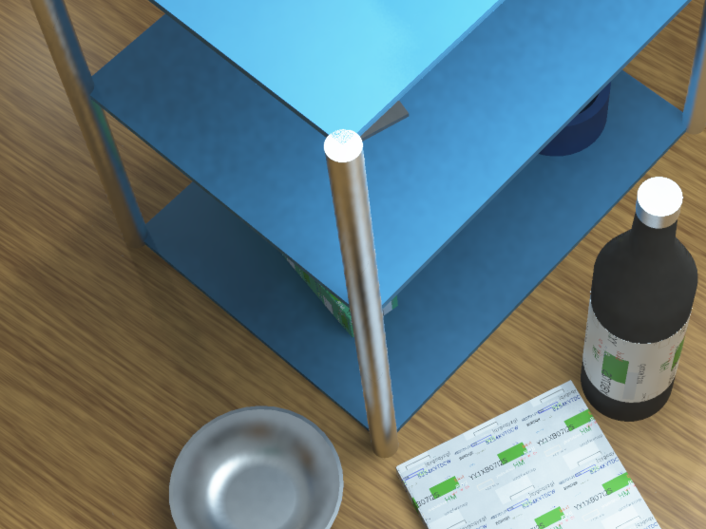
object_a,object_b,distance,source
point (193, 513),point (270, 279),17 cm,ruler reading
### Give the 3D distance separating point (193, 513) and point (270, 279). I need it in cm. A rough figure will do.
17

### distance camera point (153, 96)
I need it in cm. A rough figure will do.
100

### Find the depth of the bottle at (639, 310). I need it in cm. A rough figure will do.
95

